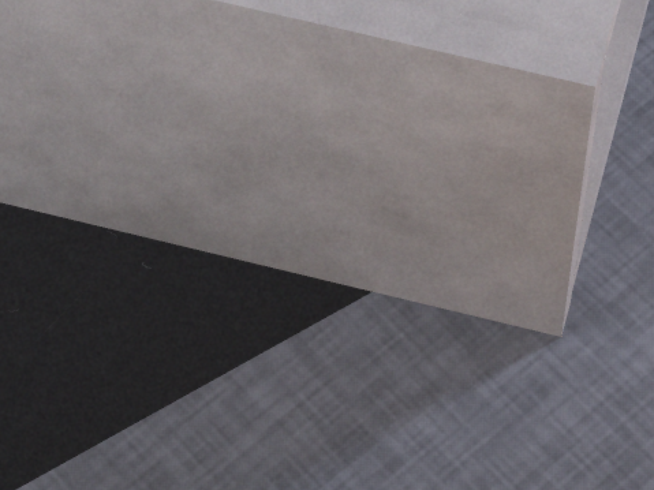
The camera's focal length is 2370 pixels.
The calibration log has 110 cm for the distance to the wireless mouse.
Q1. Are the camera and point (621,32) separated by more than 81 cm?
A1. Yep.

